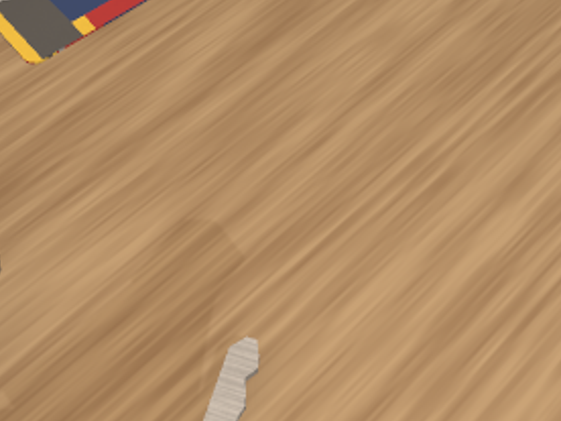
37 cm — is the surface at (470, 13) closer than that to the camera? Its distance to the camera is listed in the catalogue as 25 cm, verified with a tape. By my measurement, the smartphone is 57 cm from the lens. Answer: yes
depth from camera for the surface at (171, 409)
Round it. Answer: 19 cm
